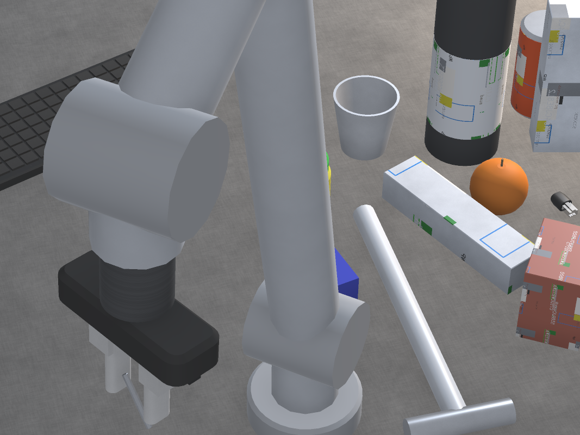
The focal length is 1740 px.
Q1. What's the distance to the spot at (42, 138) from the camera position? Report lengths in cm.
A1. 205

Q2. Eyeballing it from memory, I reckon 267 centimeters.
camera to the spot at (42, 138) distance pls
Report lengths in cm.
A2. 205

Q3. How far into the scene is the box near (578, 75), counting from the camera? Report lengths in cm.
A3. 199

